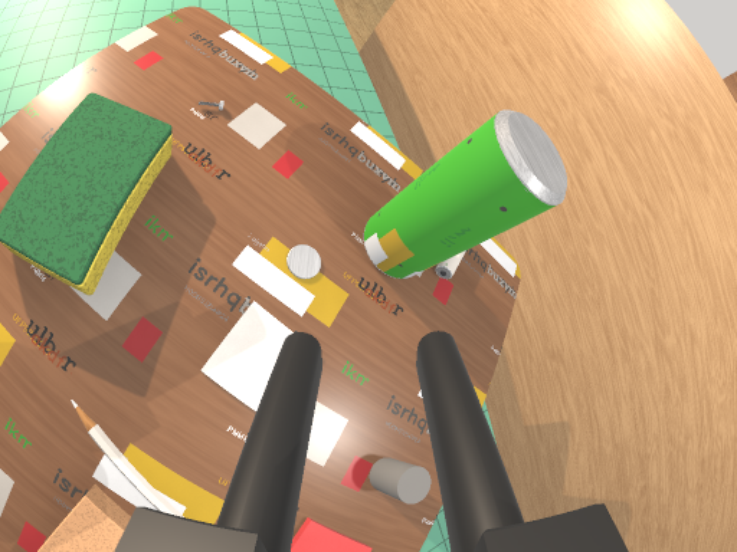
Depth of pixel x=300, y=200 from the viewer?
23 cm
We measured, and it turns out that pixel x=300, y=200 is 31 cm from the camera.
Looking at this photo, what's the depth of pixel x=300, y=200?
31 cm
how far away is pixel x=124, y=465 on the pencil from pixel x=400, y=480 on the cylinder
20.2 cm
